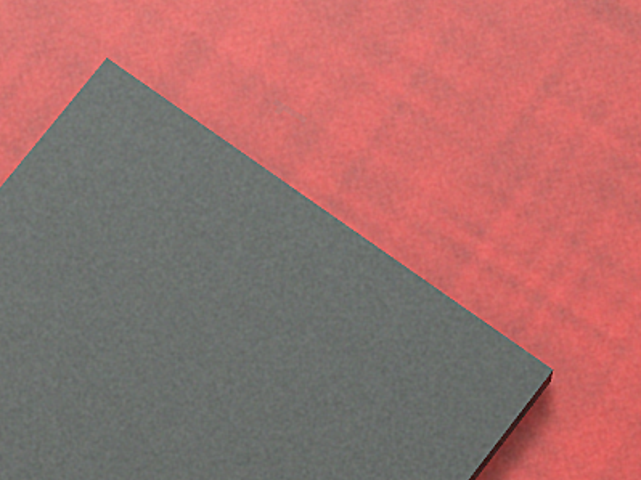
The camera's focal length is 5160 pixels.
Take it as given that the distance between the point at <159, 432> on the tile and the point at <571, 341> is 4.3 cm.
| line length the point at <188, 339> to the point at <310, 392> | 1.3 cm |
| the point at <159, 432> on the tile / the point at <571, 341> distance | 4.3 cm |
